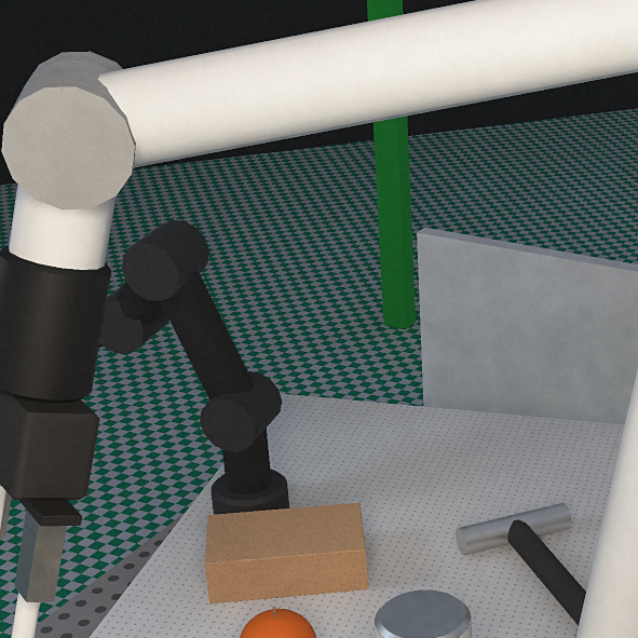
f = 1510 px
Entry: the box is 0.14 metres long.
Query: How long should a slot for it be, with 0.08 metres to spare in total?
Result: 0.22 metres
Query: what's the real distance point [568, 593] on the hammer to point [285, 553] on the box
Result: 0.25 metres
